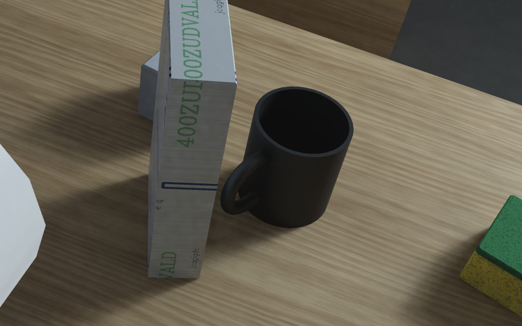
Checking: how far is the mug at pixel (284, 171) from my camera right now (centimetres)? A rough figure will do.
51 centimeters
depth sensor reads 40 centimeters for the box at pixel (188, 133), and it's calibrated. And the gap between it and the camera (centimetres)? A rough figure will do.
40 centimeters
